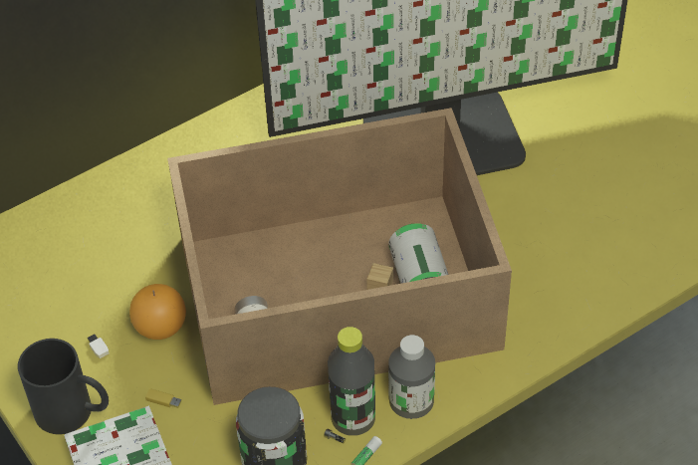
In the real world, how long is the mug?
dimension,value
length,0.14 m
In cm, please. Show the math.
True size = 14.0 cm (your figure)
No estimate is needed, so the answer is 14.0 cm.
